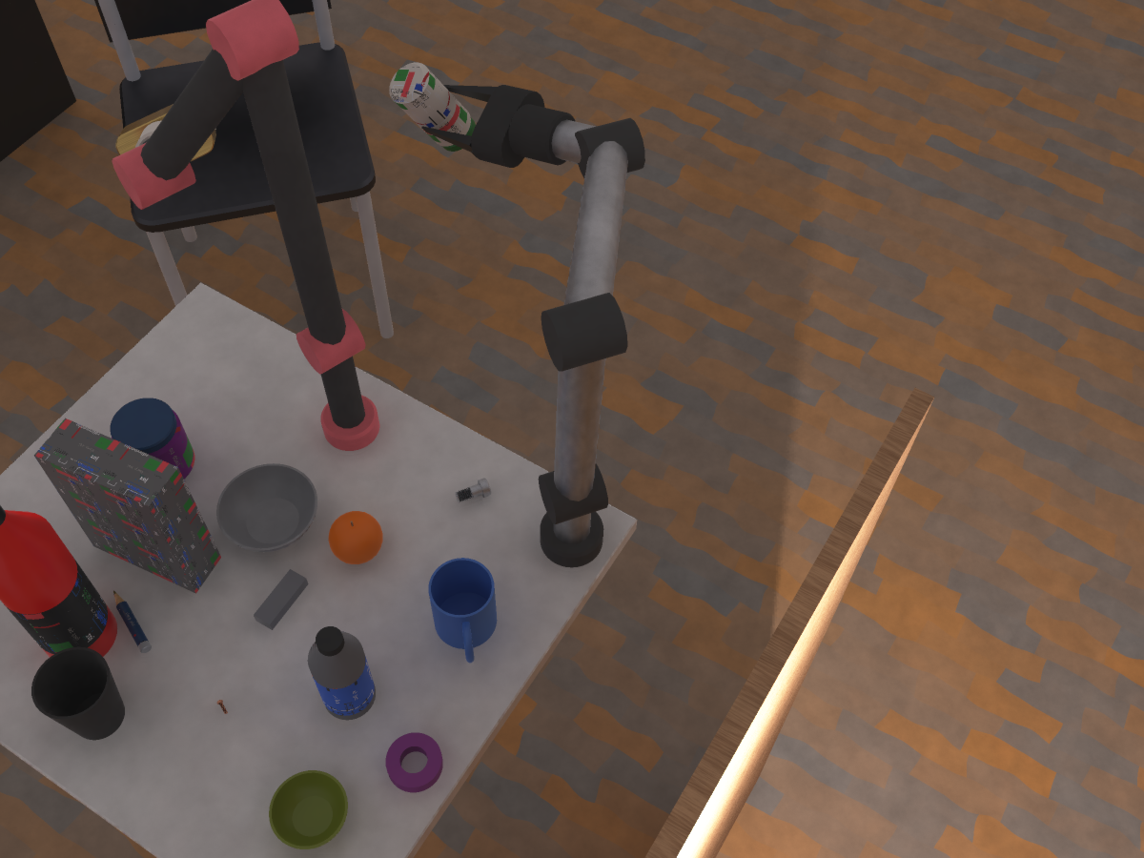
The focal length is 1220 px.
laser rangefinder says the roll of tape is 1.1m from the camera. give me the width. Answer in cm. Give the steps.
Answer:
Distance = 110.0 cm, as given
Edges: (387, 771), (440, 753)
Span in pixels = sqrt((440 - 387)^2 + (771 - 753)^2) = 56 px
Real span = distance * span in pixels / focal length = 110.0 * 56 / 1220 = 5.0 cm
